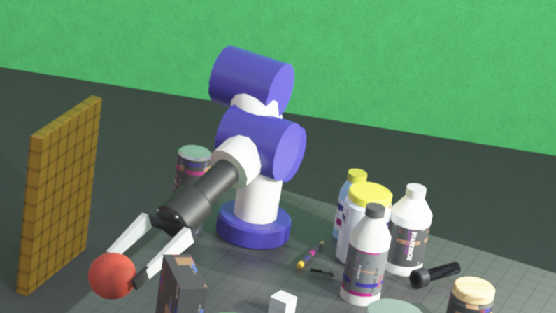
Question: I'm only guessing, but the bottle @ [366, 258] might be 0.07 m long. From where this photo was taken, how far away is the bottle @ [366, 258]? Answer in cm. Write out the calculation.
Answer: Physical size ≈ 15.7 cm
Edge pixels: (358, 304), (376, 202)
Apparent size = √((376 − 358)² + (304 − 202)²) = 104 px
Focal length ≈ 1880 px
Distance from the camera = focal length × physical size / apparent size = 1880 × 15.7 / 104 = 283.8 cm
